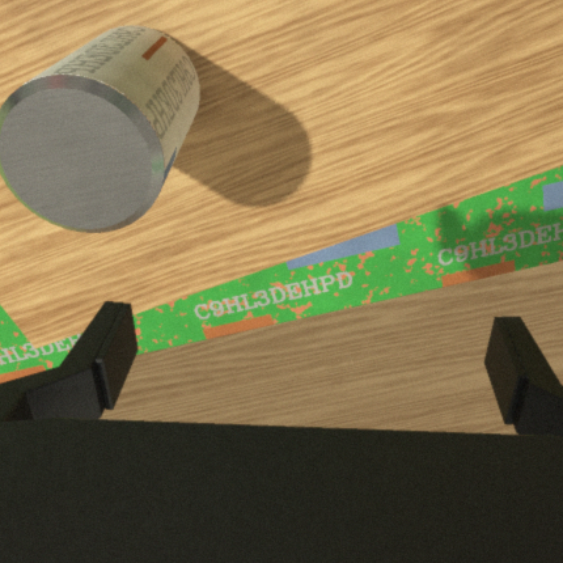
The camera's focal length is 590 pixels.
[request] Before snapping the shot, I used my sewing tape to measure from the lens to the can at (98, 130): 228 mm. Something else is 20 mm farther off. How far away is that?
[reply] 248 mm
